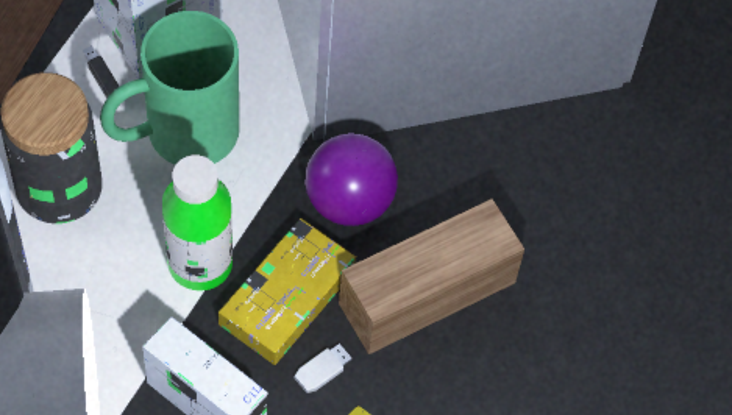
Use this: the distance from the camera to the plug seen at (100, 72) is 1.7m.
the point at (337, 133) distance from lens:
1.7m
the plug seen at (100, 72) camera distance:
1.7m
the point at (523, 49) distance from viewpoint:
1.6m
